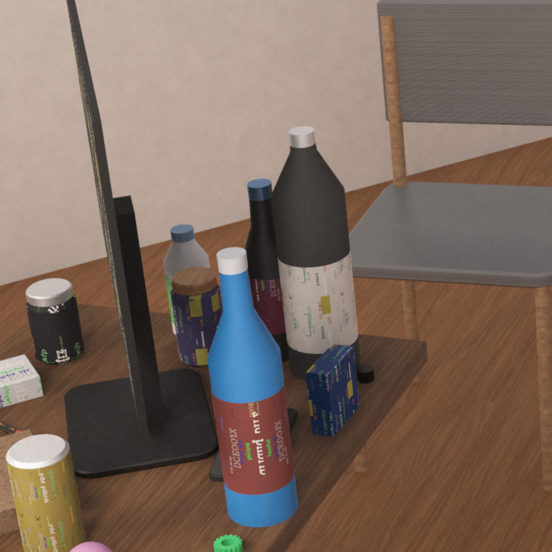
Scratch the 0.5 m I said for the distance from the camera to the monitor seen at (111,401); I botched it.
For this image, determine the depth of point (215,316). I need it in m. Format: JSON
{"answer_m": 2.1}
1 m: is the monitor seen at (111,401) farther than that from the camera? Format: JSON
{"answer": true}
